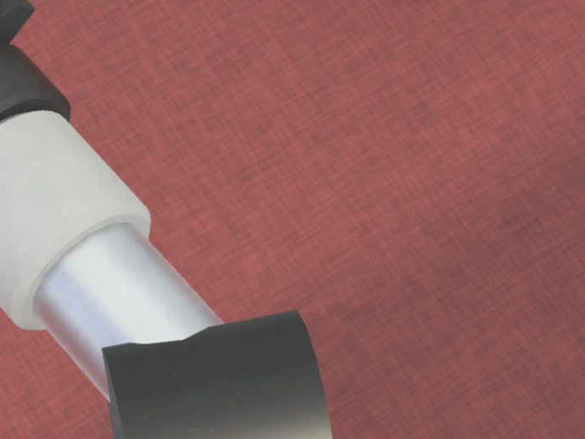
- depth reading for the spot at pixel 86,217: 29.7 inches
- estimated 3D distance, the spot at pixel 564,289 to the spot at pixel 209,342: 45.2 inches
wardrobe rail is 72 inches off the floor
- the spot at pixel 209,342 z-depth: 28.9 inches
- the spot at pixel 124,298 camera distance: 29.4 inches
